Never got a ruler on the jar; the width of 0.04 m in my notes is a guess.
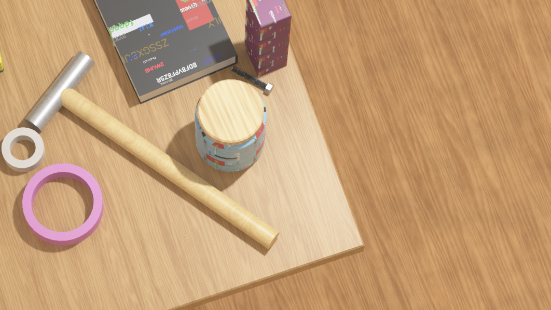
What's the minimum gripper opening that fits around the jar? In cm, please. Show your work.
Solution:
Depth ≈ 247.1 cm
Opposite edges: (195, 125), (265, 125)
Size in pixels = 265 - 195 = 70 px
Focal length ≈ 2070 px
Physical size = depth × size in pixels / focal length = 247.1 × 70 / 2070 = 8.4 cm
